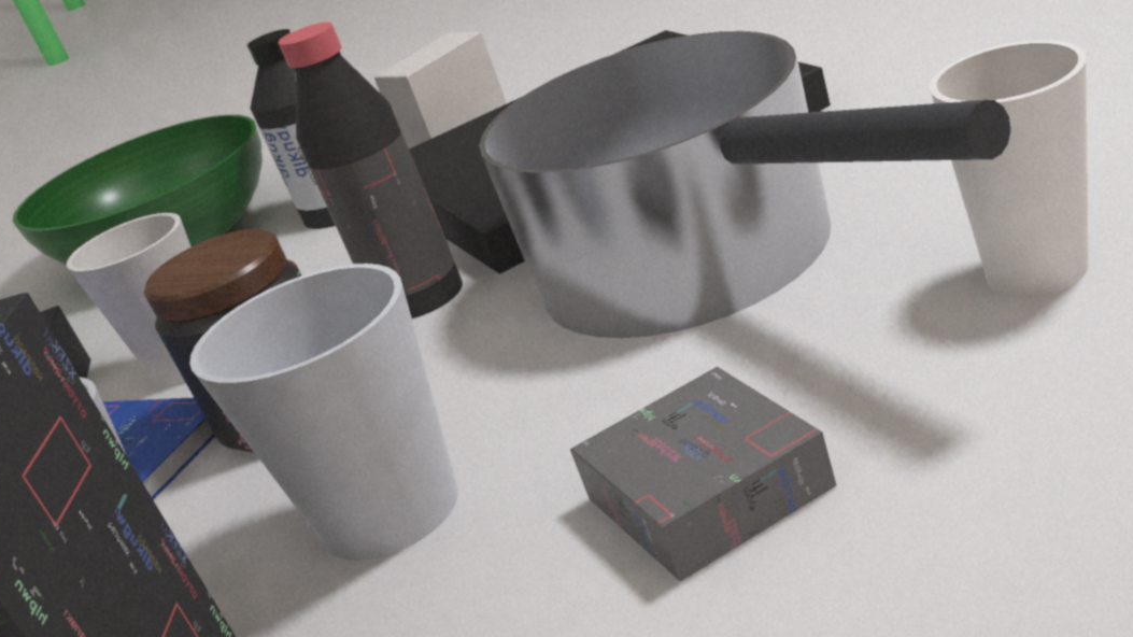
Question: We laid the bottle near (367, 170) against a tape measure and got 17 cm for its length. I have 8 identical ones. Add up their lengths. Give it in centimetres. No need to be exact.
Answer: That comes to 136 cm.

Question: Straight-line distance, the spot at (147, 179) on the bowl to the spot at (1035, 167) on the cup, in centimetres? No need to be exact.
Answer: Straight line: 75 cm.

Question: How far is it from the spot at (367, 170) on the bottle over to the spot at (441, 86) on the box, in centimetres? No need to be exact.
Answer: I get 27 cm.

